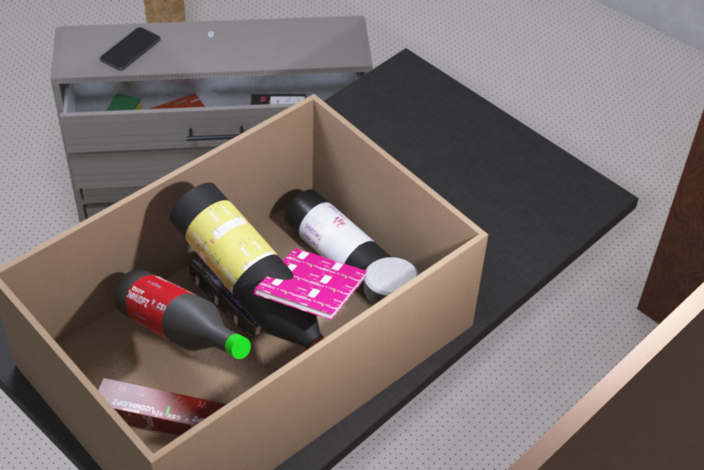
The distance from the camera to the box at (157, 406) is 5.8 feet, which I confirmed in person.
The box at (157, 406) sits 5.8 feet from the camera.
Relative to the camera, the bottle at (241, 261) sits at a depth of 5.7 feet.
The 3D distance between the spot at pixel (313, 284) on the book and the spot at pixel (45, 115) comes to 6.9 feet.
